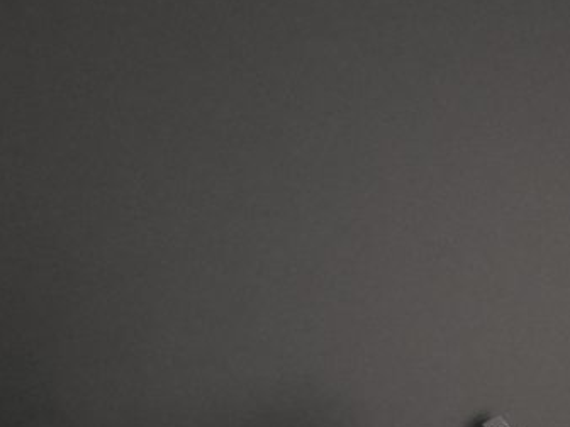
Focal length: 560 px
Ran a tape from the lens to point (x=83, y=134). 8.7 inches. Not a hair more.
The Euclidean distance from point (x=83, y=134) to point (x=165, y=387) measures 4.1 inches.
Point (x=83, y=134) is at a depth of 8.7 inches.
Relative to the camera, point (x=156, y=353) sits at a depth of 7.6 inches.
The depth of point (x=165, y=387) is 7.5 inches.
